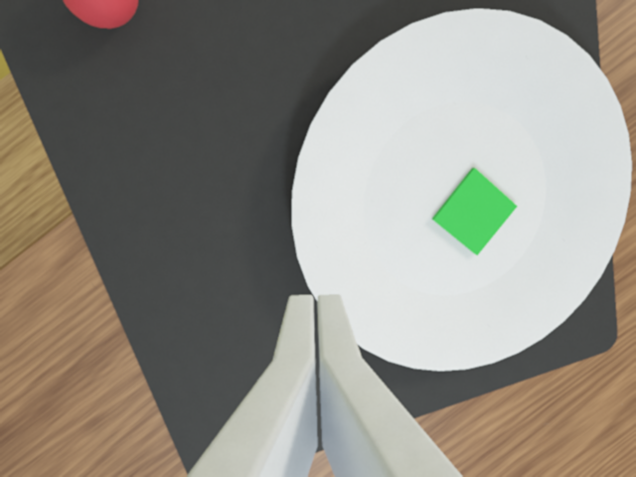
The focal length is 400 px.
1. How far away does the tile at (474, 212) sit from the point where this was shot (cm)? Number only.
29.8
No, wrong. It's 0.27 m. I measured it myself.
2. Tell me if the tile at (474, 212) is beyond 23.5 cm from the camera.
Yes
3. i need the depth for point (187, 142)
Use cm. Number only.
23.9
